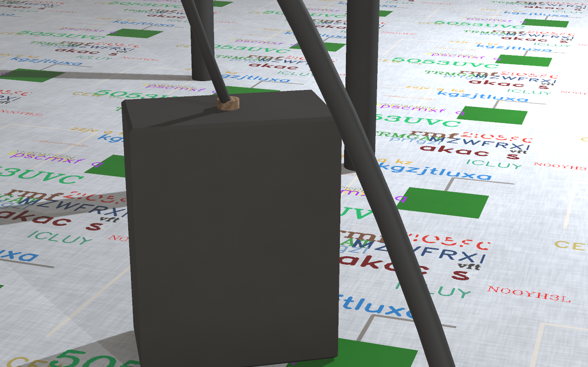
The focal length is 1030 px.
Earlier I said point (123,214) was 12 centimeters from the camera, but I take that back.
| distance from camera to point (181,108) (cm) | 57 |
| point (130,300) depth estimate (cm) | 67 |
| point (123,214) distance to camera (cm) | 82 |
